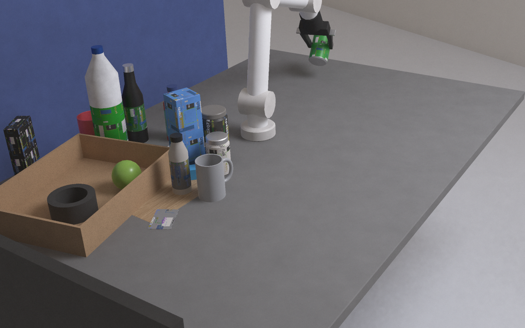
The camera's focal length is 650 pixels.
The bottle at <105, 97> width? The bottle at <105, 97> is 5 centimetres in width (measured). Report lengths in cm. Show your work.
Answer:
Actual size ≈ 5.0 cm (your figure)
Answer: 5.0 cm
